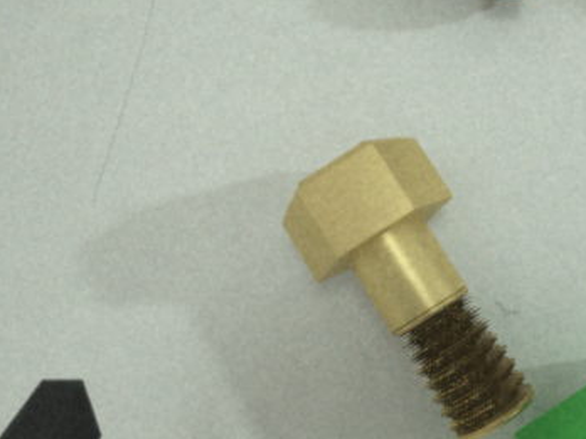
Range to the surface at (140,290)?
162 mm.

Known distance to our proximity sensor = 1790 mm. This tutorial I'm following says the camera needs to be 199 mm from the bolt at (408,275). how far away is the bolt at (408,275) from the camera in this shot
119 mm.

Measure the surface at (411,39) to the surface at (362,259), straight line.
63 mm.

